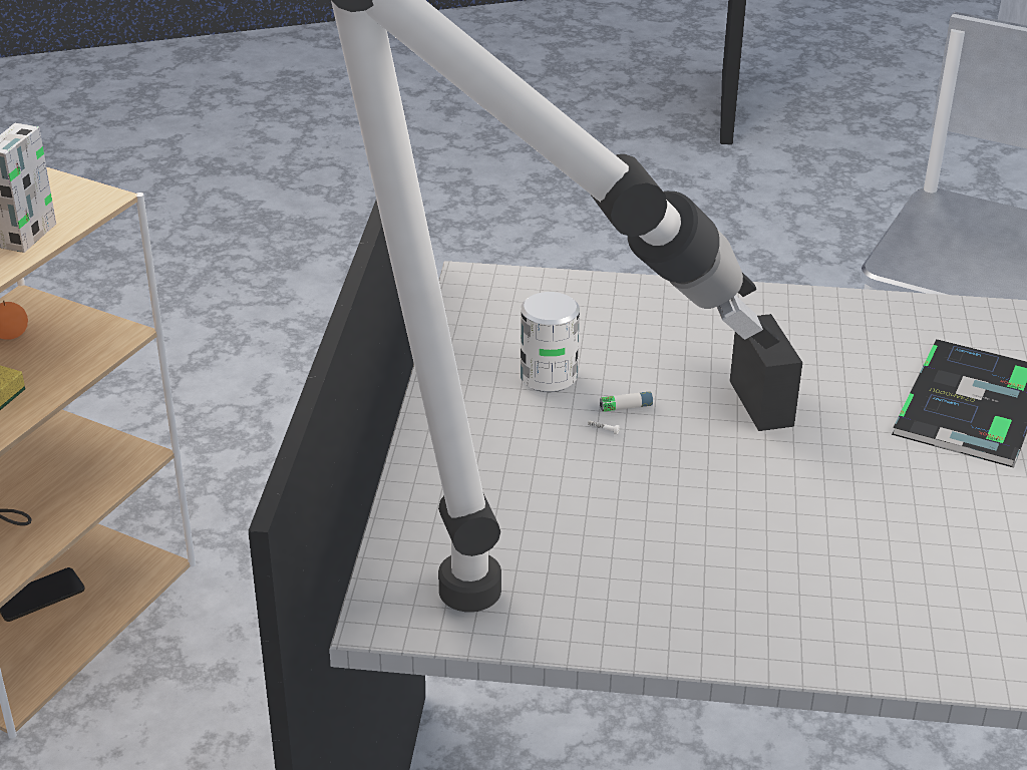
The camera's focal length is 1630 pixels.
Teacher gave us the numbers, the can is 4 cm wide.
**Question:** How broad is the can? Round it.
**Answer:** 4 cm

